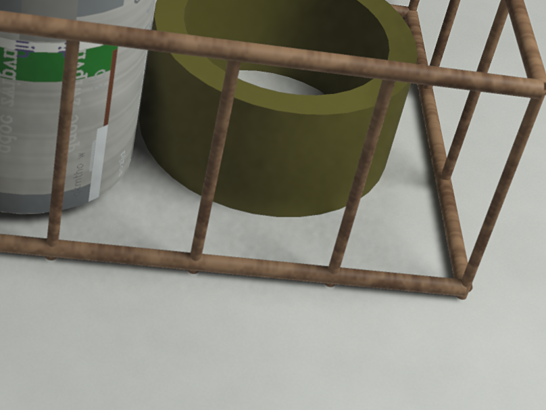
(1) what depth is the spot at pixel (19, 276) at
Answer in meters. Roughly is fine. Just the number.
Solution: 0.46
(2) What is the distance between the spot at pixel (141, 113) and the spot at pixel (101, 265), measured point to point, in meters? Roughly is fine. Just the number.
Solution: 0.08
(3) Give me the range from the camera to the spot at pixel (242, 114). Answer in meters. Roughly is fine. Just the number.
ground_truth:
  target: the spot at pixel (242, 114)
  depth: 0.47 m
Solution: 0.47
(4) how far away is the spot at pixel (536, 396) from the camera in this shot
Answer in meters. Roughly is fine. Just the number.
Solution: 0.46
